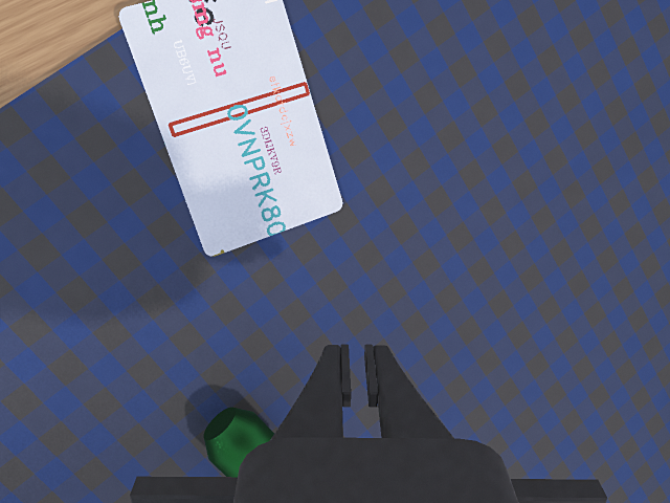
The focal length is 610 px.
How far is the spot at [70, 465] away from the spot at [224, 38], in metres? 0.156 m
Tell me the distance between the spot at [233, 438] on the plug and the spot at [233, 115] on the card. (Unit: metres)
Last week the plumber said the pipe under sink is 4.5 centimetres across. 0.111 m
